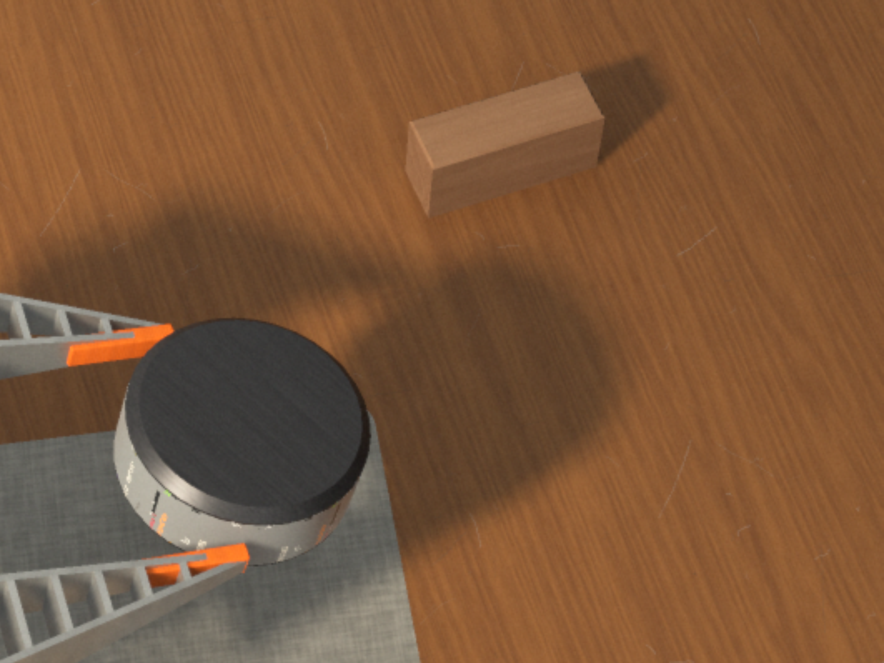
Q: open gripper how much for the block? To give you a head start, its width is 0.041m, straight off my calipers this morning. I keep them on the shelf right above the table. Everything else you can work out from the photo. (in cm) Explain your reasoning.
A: Actual size = 4.1 cm (from the question)
Answer: 4.1 cm
